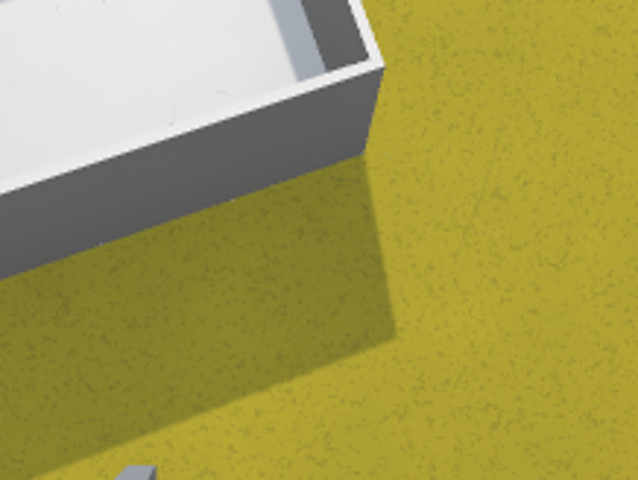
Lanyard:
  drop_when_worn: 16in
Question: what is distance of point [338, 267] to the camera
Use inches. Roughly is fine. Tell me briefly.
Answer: 11in.

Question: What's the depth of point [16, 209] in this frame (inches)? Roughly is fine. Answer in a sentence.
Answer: It's about 8in away.

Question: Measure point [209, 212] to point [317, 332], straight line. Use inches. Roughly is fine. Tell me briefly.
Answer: About 2in.

